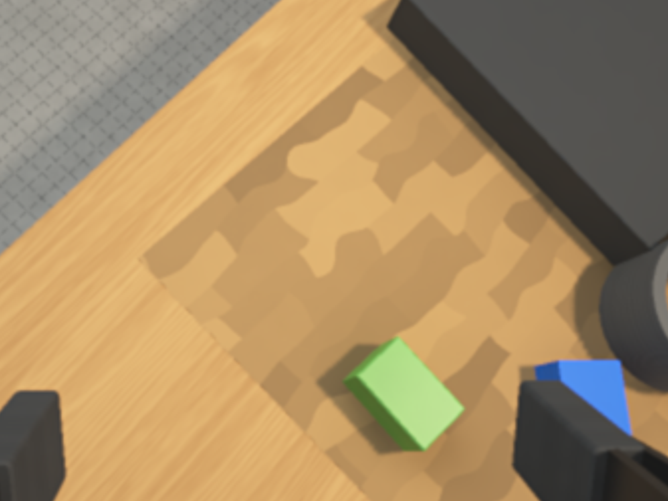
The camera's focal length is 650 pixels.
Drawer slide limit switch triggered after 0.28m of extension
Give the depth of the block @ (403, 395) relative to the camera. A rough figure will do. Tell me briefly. Depth: 0.35m.
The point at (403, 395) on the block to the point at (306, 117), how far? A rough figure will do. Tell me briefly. That's roughly 0.19m.
